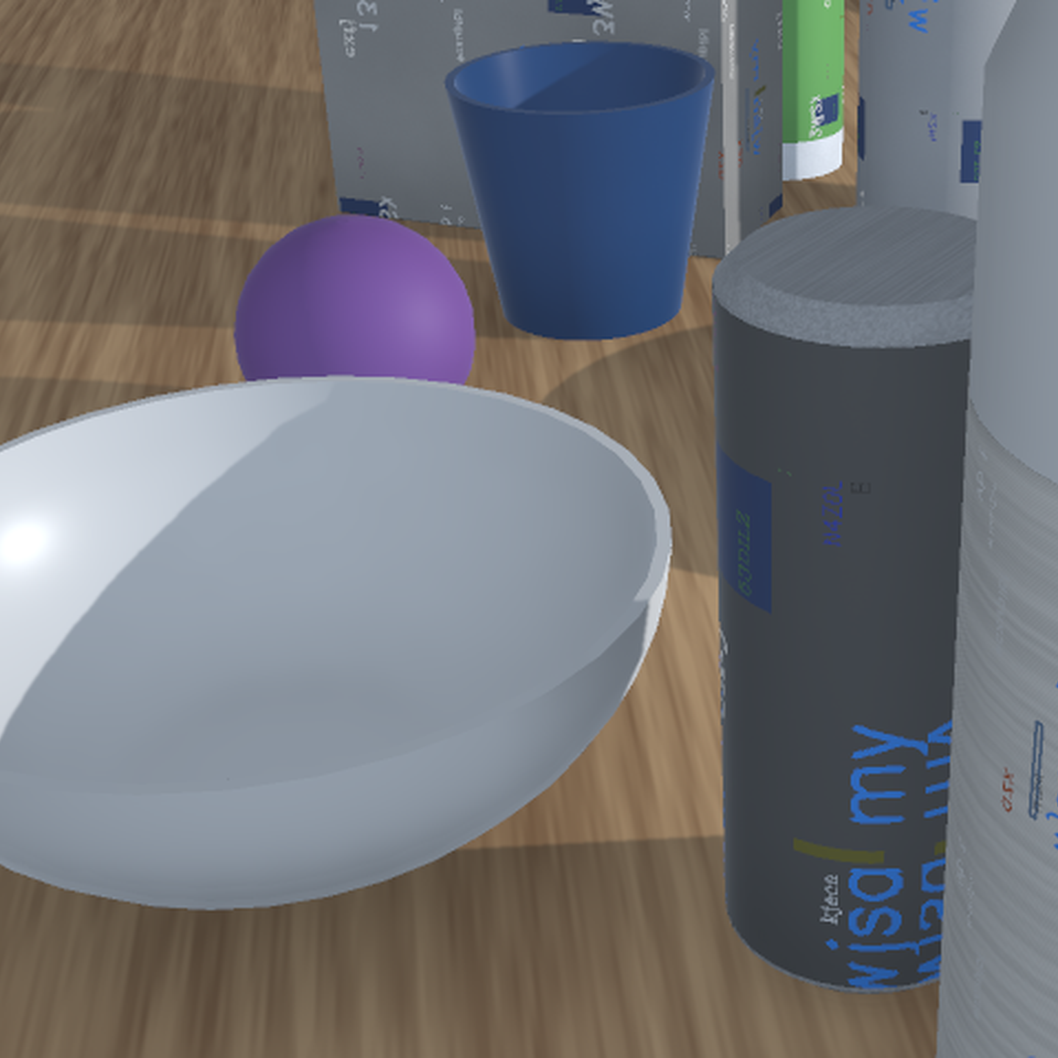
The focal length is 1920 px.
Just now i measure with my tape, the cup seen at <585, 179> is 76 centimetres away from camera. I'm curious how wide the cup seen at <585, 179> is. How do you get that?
Depth ≈ 76.0 cm (as stated)
Edge pixels: (472, 191), (697, 191)
Size in pixels = 697 - 472 = 225 px
Actual size = depth × size in pixels / focal length = 76.0 × 225 / 1920 = 8.9 cm
